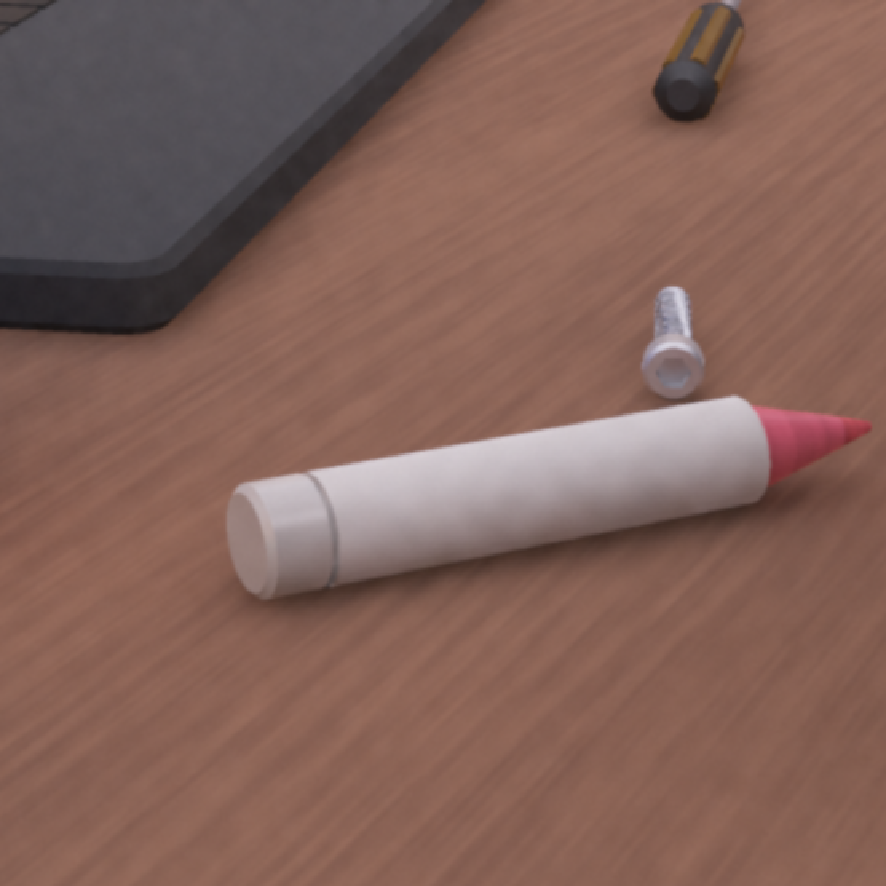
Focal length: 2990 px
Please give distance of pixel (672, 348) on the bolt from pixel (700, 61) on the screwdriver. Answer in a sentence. The 3D distance between pixel (672, 348) on the bolt and pixel (700, 61) on the screwdriver comes to 181 mm.
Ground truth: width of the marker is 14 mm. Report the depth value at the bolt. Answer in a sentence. The distance between the lens and the bolt is 438 mm.
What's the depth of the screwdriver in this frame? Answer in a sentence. The scene depth at the screwdriver is 600 mm.
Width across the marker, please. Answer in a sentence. For the marker, the width is 14 mm.
